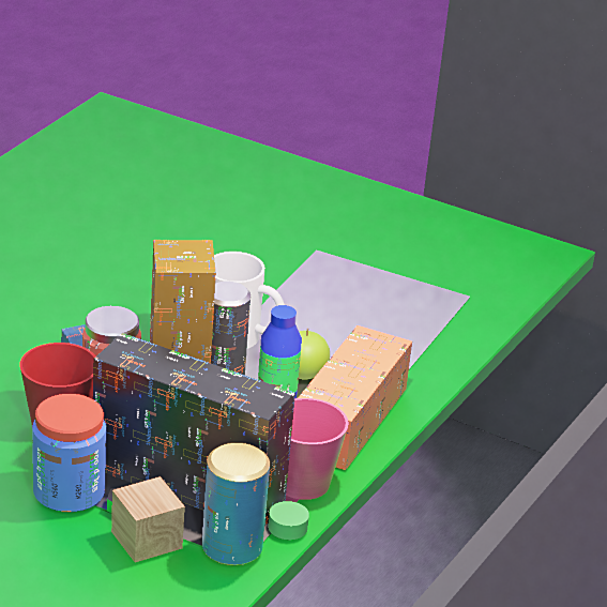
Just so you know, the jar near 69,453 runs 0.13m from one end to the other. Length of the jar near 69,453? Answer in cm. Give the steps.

Physical span = 13.0 cm (your figure)
No estimate is needed, so the answer is 13.0 cm.
